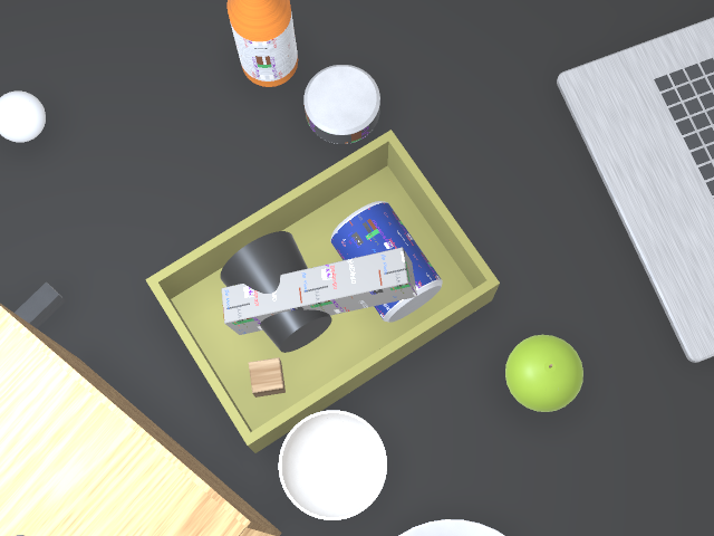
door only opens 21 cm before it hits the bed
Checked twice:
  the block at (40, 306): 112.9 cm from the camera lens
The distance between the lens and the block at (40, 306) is 112.9 cm.
